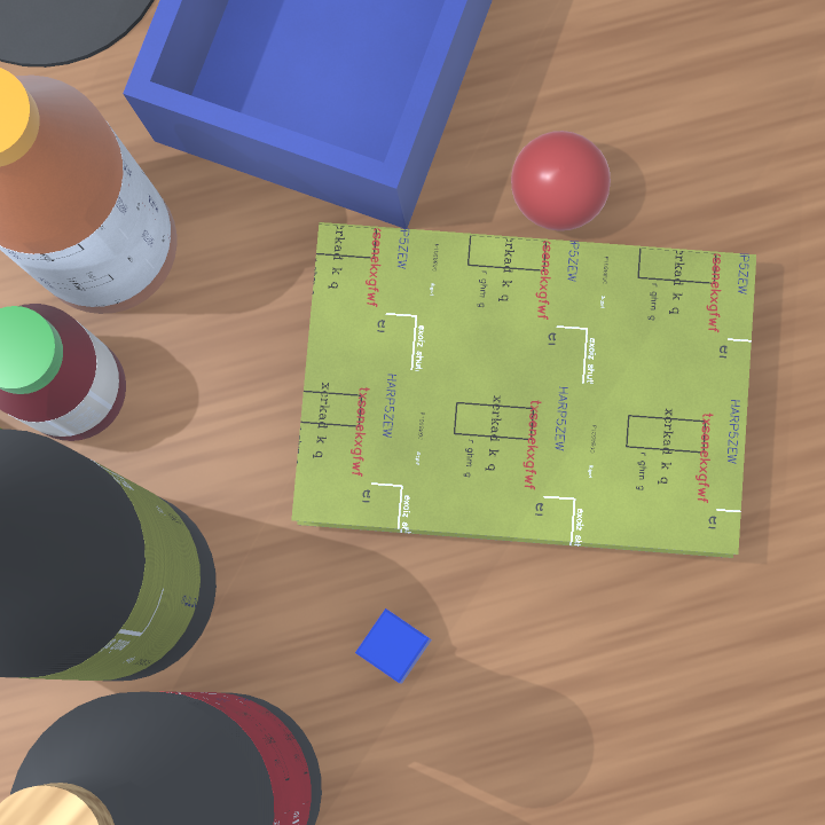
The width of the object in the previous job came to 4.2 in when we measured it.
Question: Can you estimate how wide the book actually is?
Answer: 4.8 in.

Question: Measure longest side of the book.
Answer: 6.9 in.

